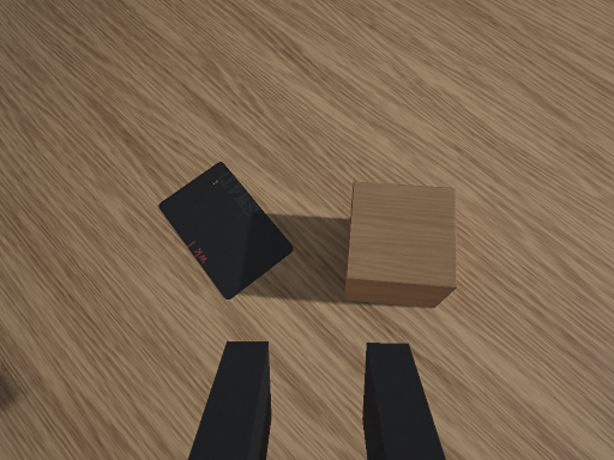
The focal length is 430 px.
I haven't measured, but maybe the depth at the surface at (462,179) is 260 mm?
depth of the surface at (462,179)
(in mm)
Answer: 291 mm.
